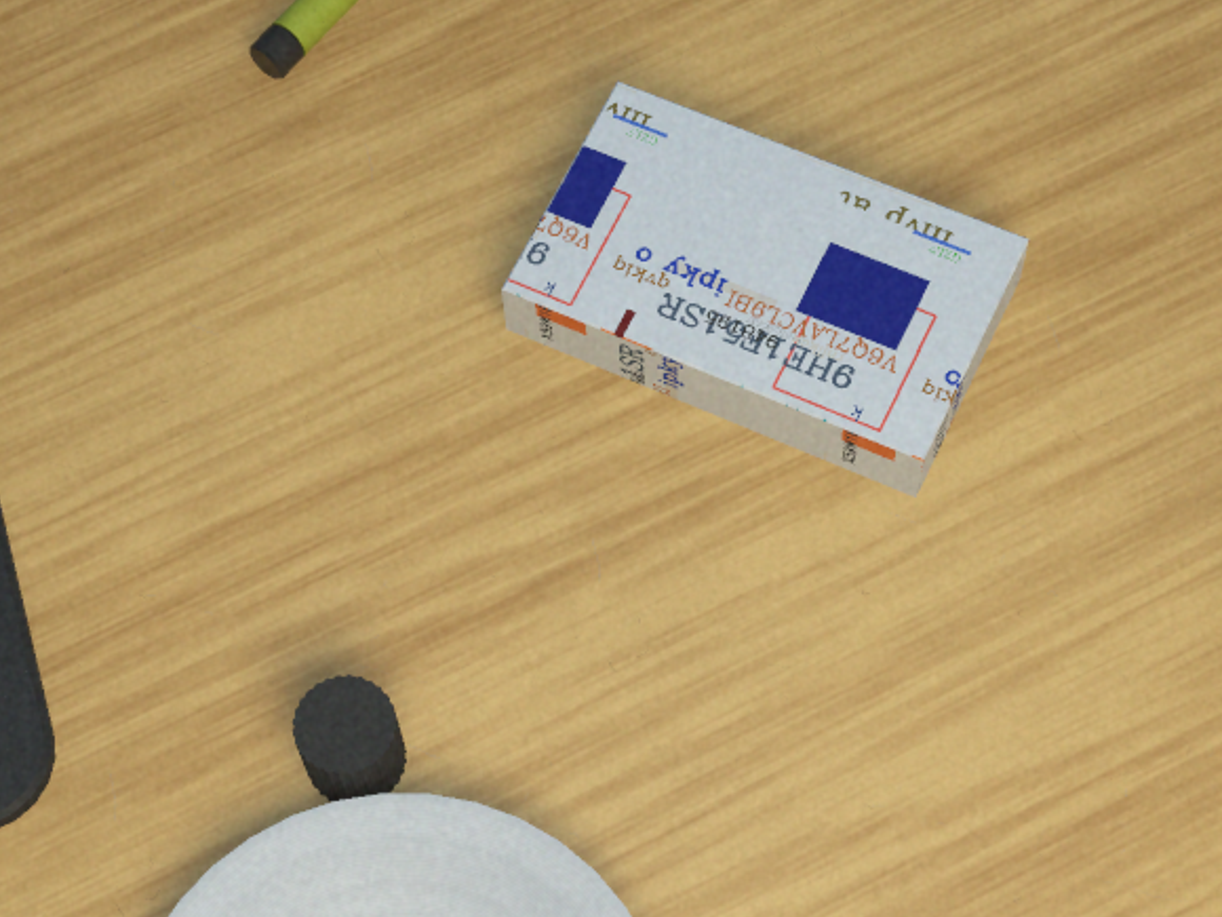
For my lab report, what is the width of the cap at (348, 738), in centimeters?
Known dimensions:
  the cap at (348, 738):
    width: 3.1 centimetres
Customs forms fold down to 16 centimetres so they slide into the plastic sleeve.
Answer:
3.1
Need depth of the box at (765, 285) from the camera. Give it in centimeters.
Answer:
84.7
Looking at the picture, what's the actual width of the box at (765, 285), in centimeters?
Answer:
9.2
